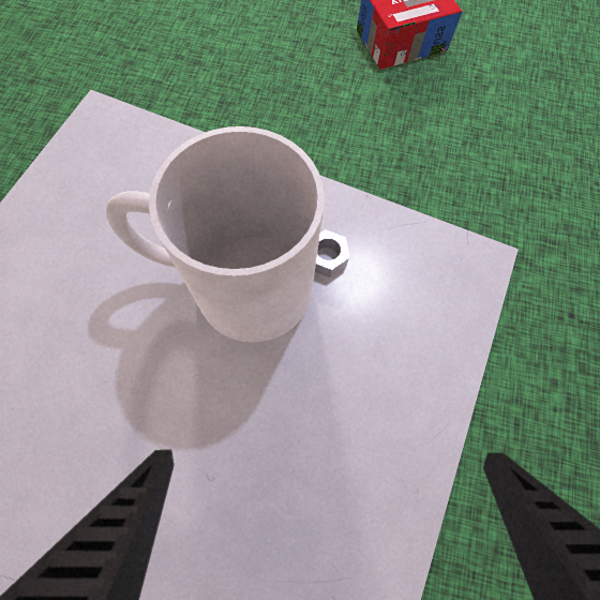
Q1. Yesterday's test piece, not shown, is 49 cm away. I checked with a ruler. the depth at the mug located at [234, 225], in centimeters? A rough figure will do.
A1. 28 cm.

